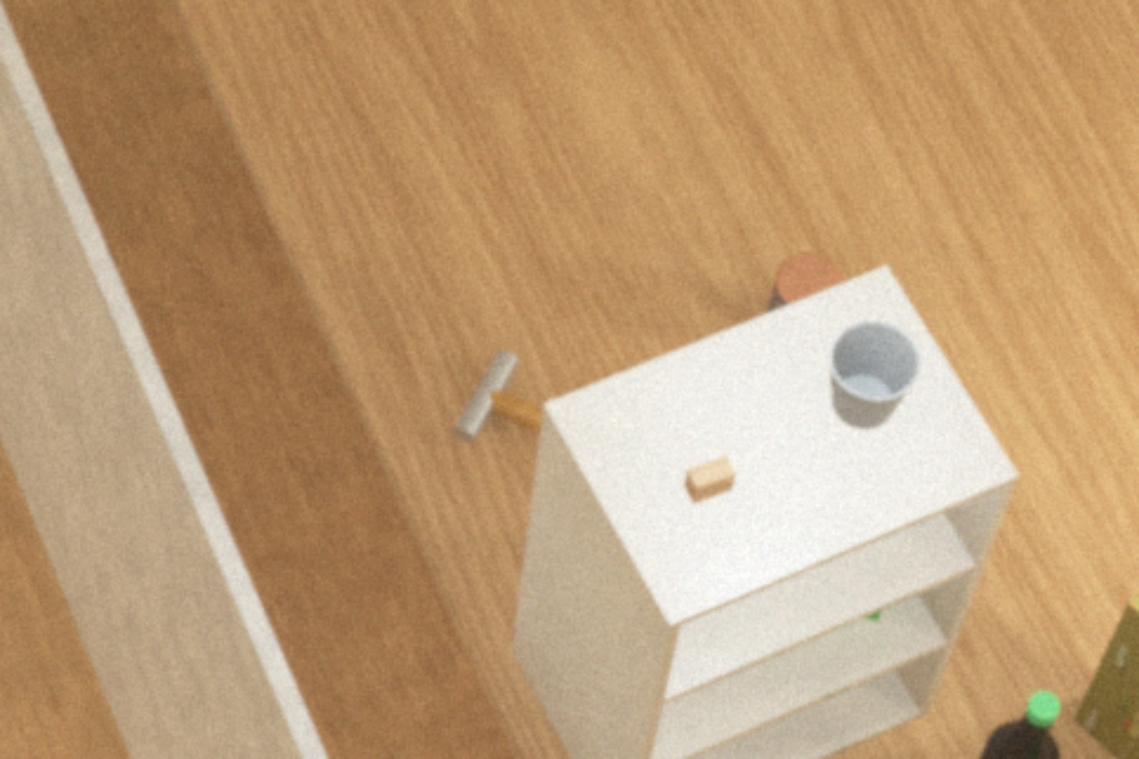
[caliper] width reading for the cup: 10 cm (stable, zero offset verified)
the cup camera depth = 396 cm
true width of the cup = 10 cm
